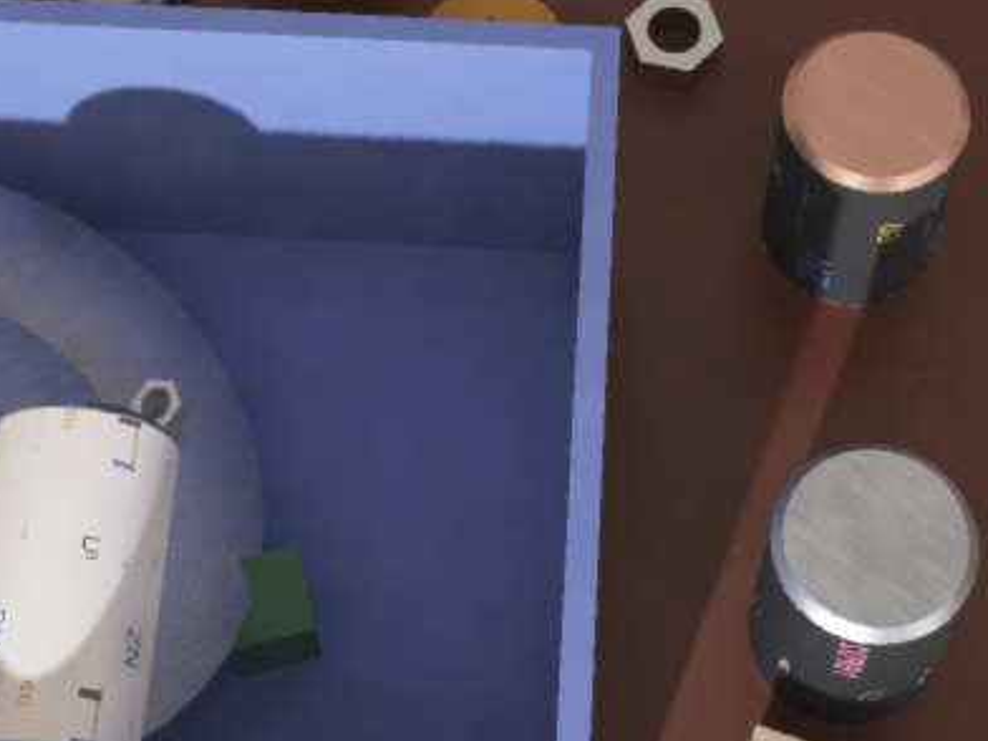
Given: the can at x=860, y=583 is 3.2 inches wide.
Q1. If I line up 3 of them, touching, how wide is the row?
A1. 9.6 inches

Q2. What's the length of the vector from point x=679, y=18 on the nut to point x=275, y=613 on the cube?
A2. 14.8 inches

